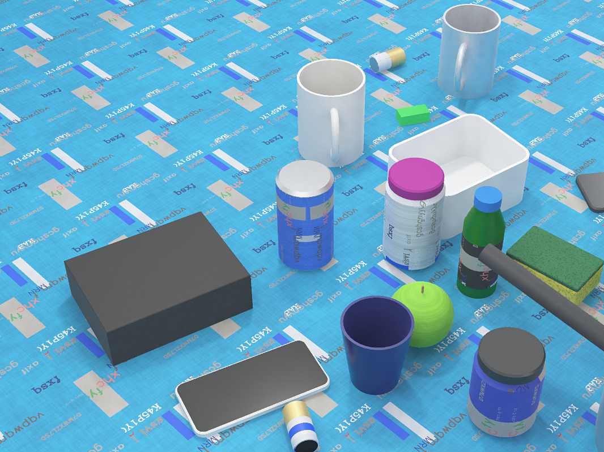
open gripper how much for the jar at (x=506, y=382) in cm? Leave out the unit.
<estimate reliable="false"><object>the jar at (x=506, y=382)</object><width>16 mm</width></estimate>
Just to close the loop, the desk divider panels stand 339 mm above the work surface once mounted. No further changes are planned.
6.9

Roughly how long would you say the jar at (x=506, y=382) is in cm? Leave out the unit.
11.2

